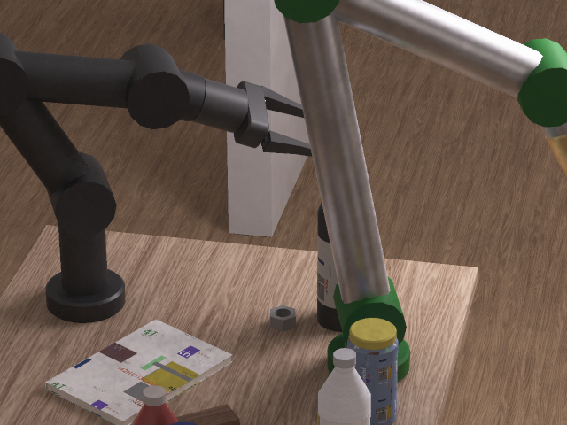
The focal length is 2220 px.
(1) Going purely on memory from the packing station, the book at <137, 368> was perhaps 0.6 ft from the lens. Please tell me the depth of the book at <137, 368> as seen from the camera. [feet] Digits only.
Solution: 10.6
